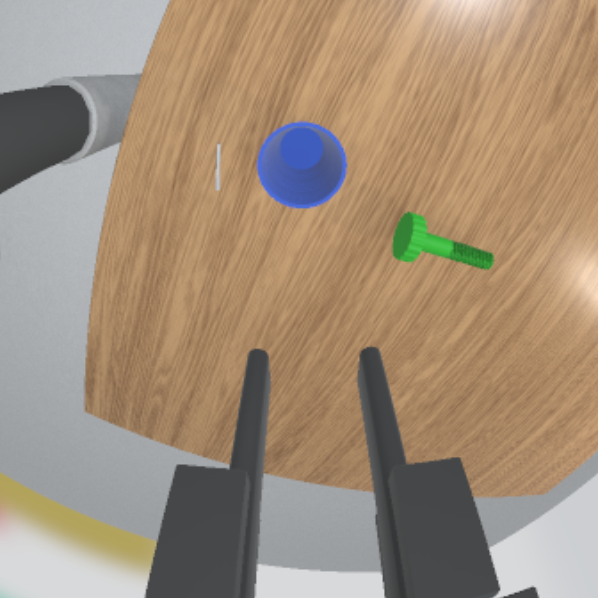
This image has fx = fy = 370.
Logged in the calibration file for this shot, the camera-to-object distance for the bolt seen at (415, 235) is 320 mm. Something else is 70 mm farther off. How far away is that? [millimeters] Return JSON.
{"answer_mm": 390}
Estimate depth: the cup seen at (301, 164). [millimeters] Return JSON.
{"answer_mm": 323}
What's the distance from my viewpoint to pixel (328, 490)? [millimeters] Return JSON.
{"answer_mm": 2443}
